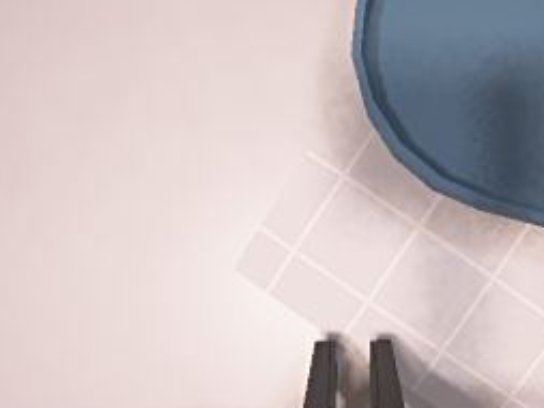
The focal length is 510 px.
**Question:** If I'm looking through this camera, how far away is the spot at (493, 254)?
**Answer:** Approx. 13.6 cm

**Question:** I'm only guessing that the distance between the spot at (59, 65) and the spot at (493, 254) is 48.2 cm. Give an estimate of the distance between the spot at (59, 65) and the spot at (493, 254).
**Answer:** Approx. 16.5 cm

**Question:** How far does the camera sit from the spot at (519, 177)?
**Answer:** Approx. 13.2 cm

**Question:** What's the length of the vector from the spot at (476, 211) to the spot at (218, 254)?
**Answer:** Approx. 7.9 cm

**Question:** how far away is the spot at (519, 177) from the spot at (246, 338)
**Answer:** Approx. 9.6 cm

